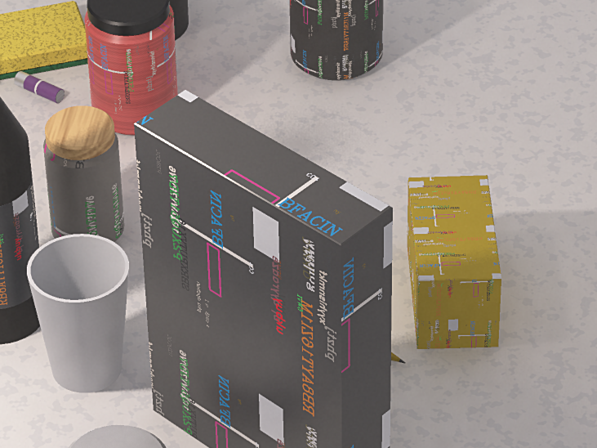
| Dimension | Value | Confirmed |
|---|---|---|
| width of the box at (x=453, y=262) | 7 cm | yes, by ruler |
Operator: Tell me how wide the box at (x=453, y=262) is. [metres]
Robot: 0.07 m
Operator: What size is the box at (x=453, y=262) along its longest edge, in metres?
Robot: 0.14 m
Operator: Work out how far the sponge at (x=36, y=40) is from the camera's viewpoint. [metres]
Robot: 2.49 m
